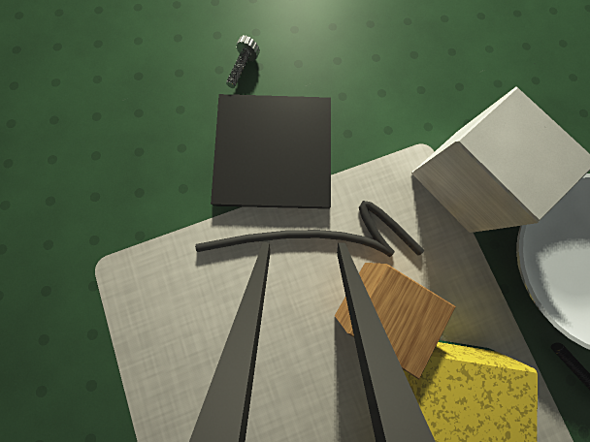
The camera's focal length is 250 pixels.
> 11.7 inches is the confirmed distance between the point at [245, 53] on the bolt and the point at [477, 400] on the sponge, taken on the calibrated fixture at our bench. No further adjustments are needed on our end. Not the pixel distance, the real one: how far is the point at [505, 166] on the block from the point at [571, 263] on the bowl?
4.8 inches
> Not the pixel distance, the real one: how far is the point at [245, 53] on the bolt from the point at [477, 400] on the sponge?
11.7 inches
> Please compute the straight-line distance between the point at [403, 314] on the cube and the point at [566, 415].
6.6 inches
